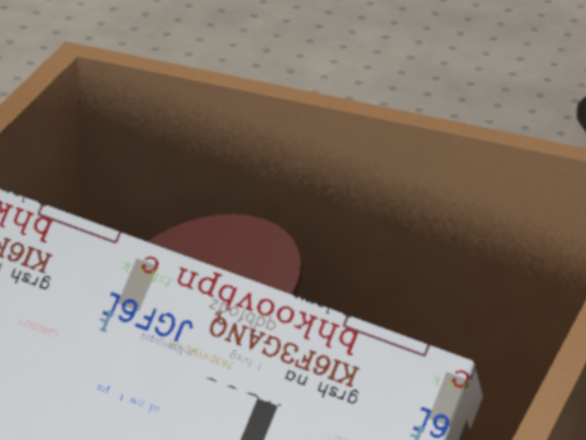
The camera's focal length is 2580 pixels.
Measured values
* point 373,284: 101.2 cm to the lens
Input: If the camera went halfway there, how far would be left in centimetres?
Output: 50.6
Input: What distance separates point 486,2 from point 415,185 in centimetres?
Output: 51.8
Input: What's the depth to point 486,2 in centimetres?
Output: 148.4
